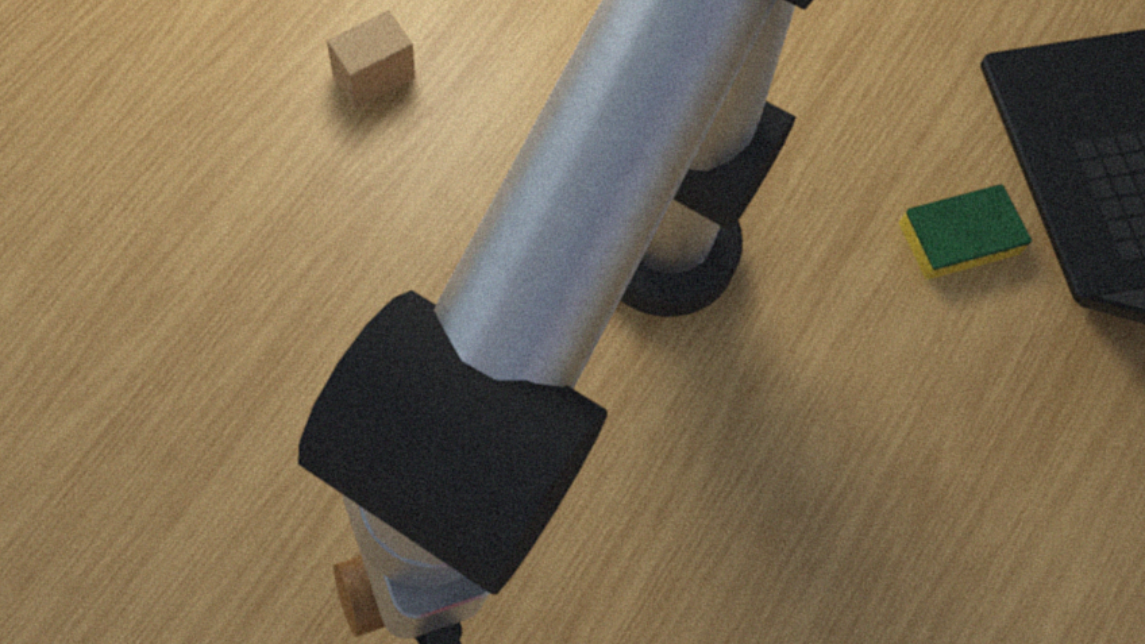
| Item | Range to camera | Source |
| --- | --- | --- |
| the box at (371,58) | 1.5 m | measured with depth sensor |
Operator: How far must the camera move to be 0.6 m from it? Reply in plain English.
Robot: That would be 0.9 m.
